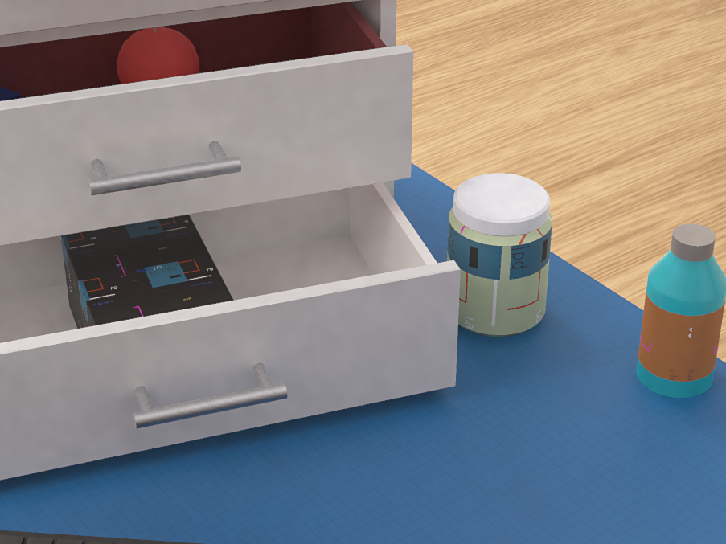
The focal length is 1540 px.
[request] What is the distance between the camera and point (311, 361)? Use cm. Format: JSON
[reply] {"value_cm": 106}
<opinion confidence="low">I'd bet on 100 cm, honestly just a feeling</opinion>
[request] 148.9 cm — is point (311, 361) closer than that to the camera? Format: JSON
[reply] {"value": true}
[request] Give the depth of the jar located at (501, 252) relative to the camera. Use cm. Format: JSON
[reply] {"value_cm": 114.1}
